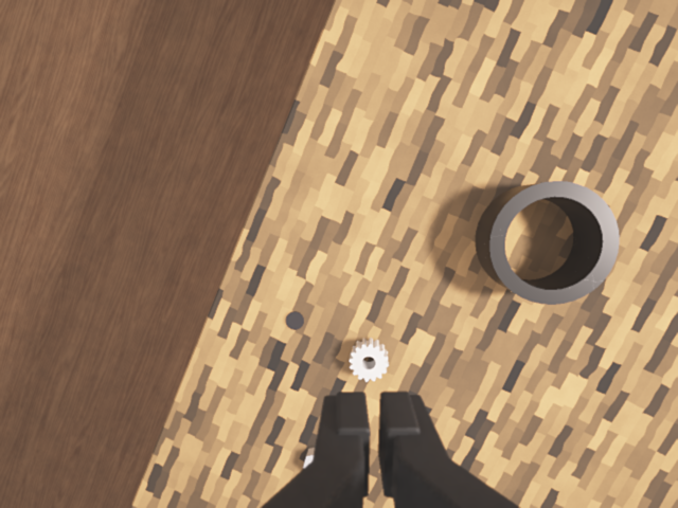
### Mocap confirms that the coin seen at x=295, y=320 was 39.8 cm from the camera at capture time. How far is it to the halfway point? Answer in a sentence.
That comes to 19.9 cm.

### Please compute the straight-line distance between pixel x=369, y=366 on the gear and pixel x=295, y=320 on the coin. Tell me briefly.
Straight line: 8.5 cm.

